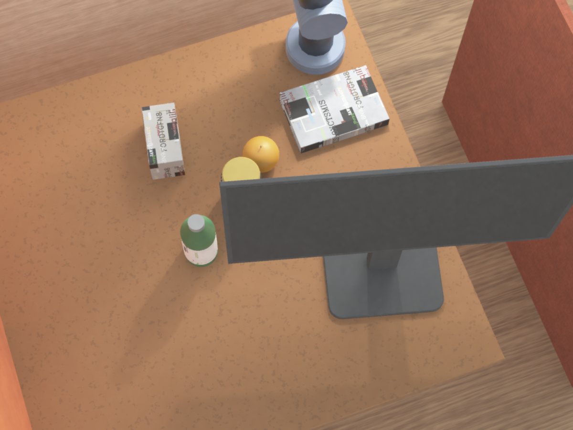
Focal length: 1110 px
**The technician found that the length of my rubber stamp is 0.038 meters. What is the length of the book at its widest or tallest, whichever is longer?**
Approximately 0.19 meters

